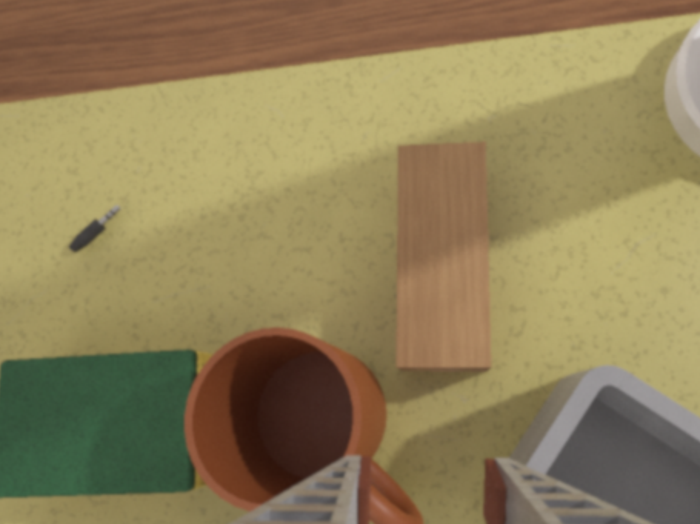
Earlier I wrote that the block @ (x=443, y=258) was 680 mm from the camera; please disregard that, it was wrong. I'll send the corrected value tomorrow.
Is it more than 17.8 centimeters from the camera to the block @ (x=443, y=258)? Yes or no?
yes
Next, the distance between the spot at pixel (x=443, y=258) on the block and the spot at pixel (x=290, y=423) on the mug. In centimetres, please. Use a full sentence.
The direct distance between the spot at pixel (x=443, y=258) on the block and the spot at pixel (x=290, y=423) on the mug works out to 11.1 centimeters.
